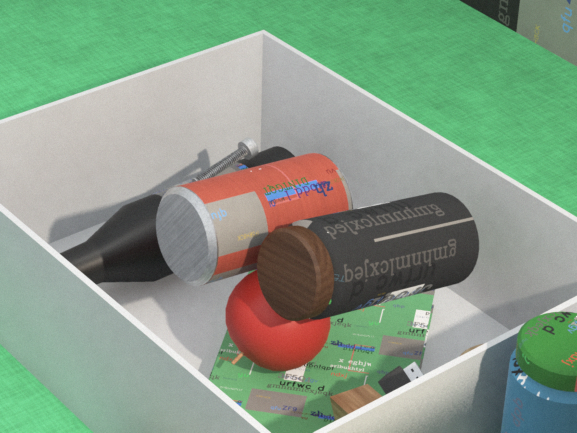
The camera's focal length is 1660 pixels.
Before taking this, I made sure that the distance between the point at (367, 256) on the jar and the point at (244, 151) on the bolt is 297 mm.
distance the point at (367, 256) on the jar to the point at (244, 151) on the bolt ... 297 mm
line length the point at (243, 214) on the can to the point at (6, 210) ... 203 mm
